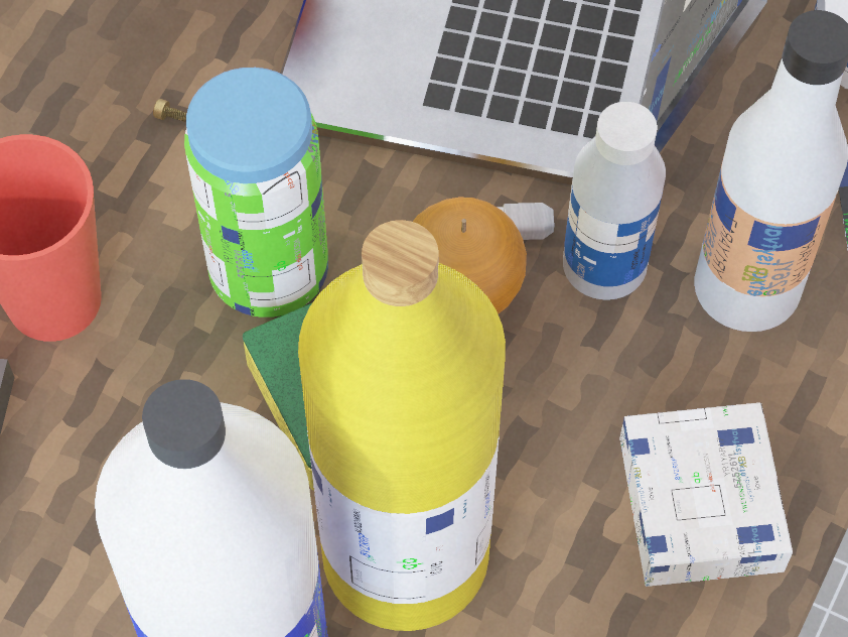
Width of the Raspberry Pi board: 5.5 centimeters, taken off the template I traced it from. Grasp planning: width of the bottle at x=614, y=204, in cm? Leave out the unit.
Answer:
4.6
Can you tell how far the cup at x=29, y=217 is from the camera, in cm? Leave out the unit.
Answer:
110.6
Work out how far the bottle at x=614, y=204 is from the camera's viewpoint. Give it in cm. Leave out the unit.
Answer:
104.1
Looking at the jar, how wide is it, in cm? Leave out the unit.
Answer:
6.6
